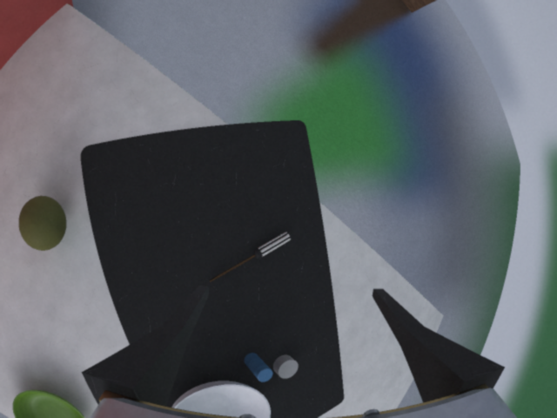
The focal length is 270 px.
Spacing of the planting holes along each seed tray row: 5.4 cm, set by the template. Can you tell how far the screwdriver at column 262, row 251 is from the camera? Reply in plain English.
Its depth is about 42.4 cm.
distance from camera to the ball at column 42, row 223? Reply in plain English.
Its depth is about 22.8 cm.
